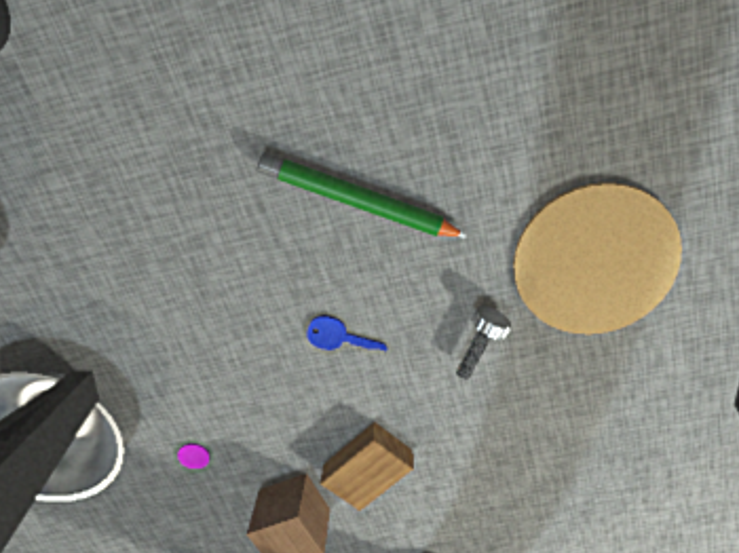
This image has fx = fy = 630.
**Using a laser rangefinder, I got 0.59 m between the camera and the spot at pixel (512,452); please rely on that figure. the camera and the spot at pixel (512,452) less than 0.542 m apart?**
No

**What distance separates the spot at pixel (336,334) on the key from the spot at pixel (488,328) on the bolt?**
Around 0.129 m

